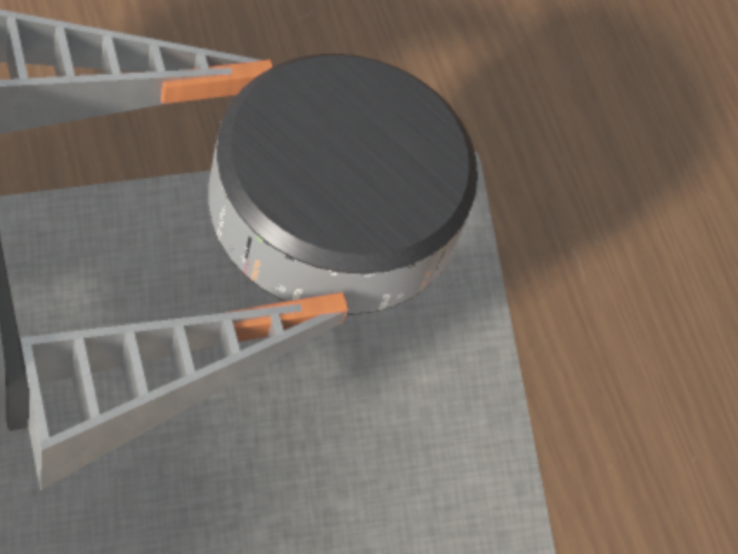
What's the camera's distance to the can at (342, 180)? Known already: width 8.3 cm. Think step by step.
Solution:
Physical size ~ 8.3 cm (given)
Edges: (215, 155), (471, 210)
Apparent size = sqrt((471 - 215)**2 + (210 - 155)**2) = 262 px
Focal length ~ 1610 px
Distance = focal length * physical size / apparent size = 1610 * 8.3 / 262 = 51.0 cm
